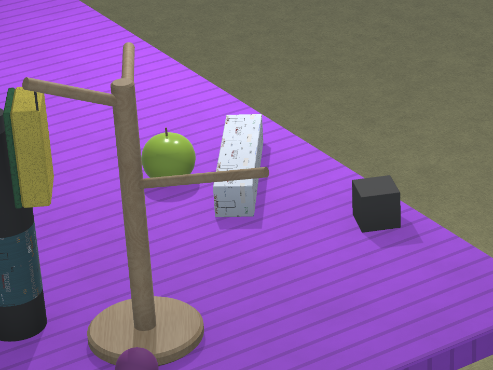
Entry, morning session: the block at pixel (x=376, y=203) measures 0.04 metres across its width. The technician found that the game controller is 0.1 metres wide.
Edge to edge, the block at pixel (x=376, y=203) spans 0.04 metres.
